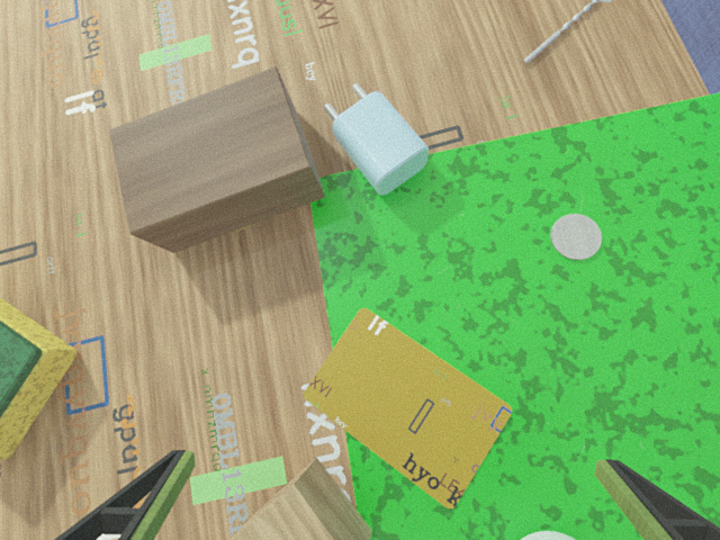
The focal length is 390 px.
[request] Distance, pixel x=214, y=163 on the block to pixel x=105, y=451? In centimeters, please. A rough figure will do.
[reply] 16 centimetres
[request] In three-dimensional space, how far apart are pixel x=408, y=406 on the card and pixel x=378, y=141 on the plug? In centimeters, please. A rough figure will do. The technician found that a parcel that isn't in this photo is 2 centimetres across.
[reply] 13 centimetres
